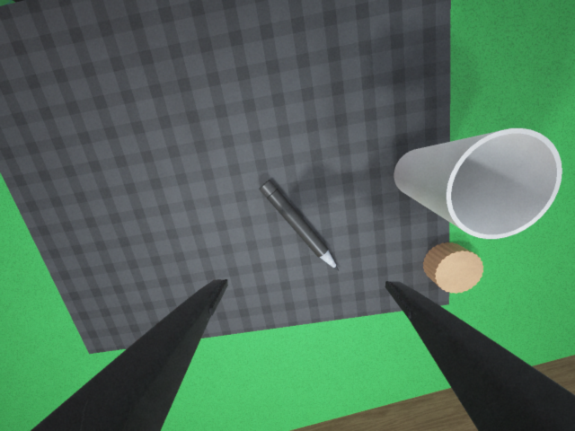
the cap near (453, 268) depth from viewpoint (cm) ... 26.8
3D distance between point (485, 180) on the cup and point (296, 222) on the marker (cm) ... 17.9
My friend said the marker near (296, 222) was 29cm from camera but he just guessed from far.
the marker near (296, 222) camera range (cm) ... 26.6
